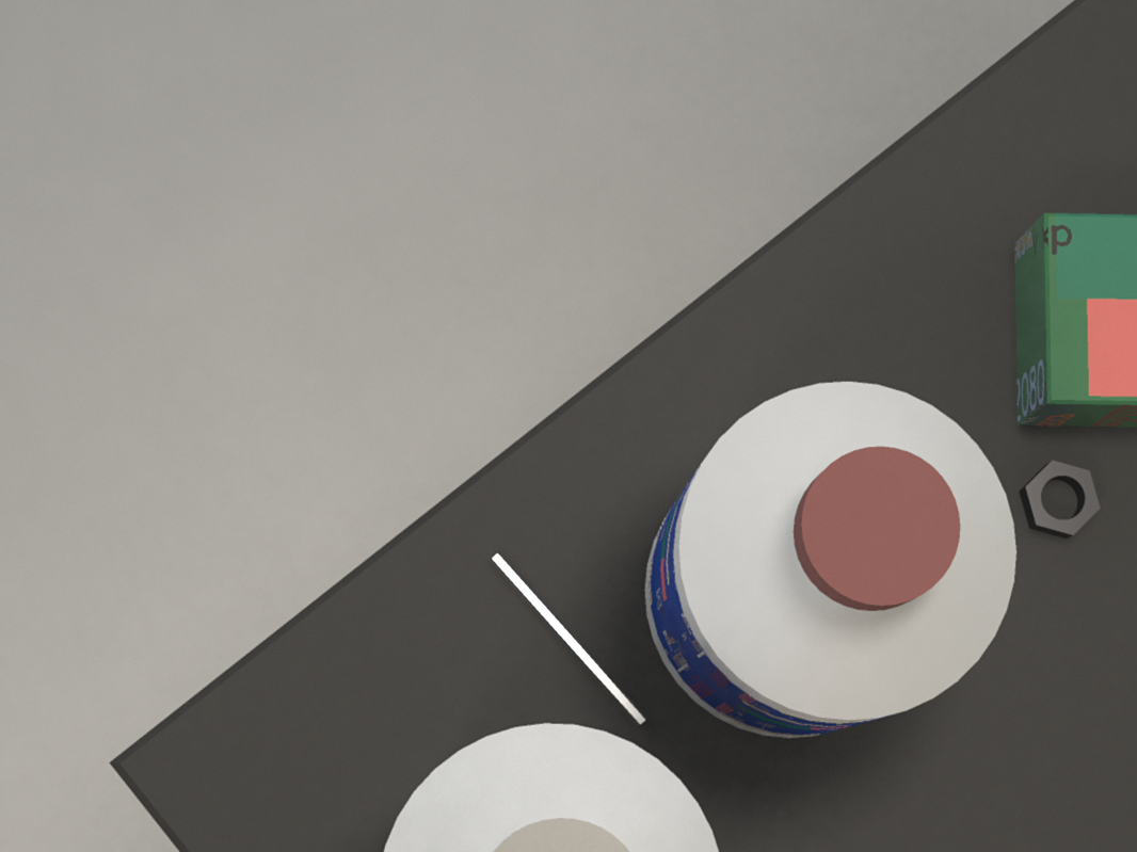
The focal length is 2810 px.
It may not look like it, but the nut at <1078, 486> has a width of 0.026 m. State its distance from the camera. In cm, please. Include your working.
Real size ≈ 2.6 cm (your figure)
Endpoints: (1031, 528), (1088, 470)
Size in the image = √((1088 − 1031)² + (528 − 470)²) = 81 px
Distance = focal length × real size / size in the image = 2810 × 2.6 / 81 = 90.2 cm
